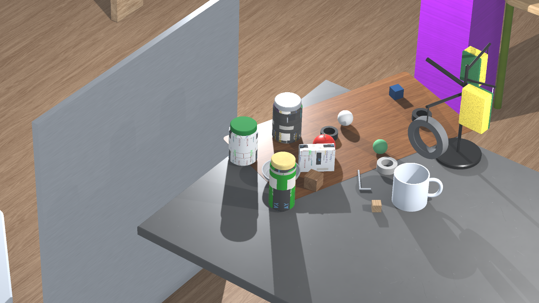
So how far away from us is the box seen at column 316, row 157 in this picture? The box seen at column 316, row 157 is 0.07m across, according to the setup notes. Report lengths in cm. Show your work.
Actual size ~ 7.0 cm (given)
Opposite edges: (298, 158), (334, 157)
Size in the image = sqrt((334 - 298)**2 + (158 - 157)**2) = 36 px
Focal length ~ 1830 px
Depth = focal length * actual size / size in the image = 1830 * 7.0 / 36 = 355.8 cm
